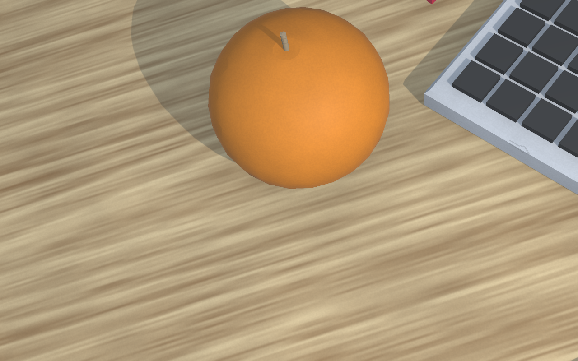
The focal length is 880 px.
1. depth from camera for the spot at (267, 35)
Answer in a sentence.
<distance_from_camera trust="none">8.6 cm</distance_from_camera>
The range from the camera to the spot at (267, 35) is 37.1 cm.
